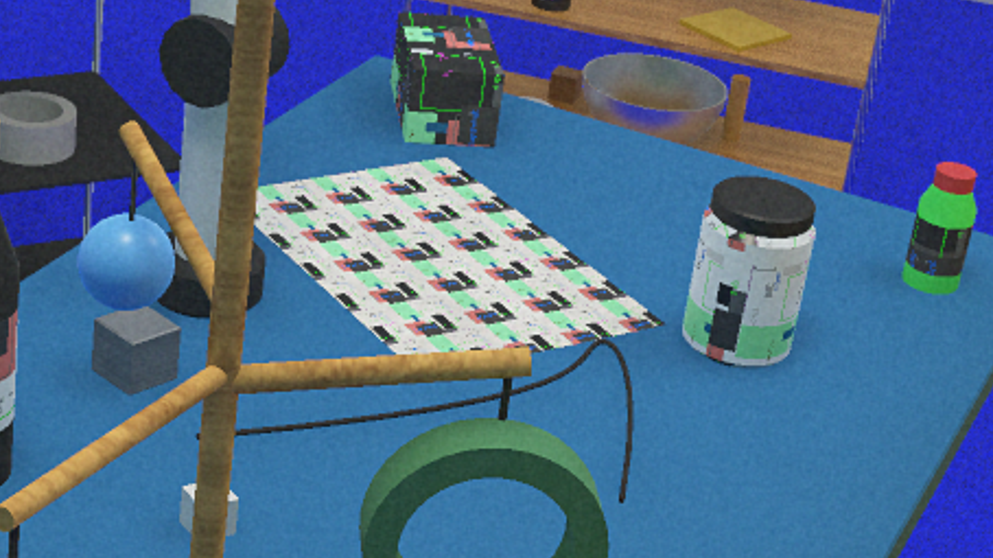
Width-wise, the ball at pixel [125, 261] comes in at 4.1 cm.
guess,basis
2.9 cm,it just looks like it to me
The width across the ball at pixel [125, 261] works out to 4.1 cm.
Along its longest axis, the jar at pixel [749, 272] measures 13.4 cm.
